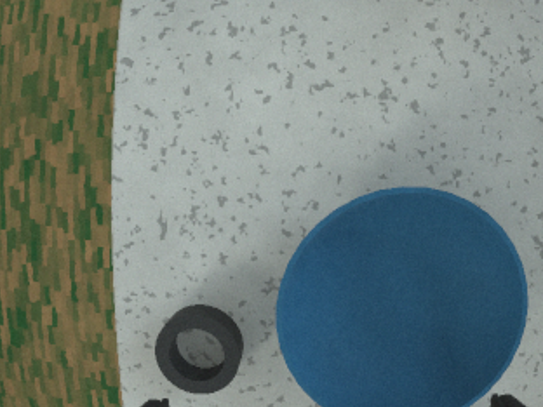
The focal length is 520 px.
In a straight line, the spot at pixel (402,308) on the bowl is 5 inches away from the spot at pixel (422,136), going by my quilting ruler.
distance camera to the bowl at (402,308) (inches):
14.5
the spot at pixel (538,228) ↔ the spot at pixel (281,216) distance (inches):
7.8
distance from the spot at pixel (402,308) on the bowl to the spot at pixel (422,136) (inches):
5
